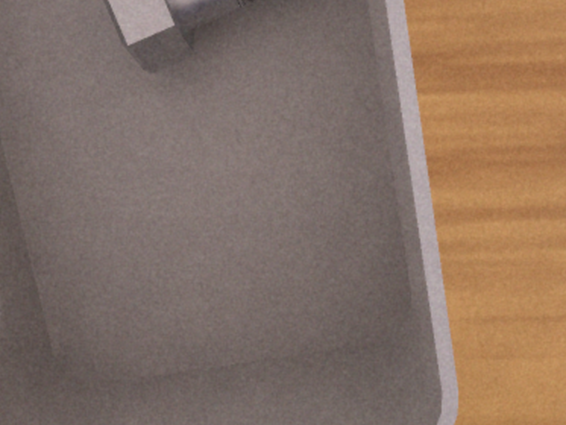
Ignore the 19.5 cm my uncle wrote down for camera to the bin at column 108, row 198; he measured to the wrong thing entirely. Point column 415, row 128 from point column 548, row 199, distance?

Roughly 9.7 cm in a straight line.

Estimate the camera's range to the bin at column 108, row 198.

About 23.6 cm from the camera.

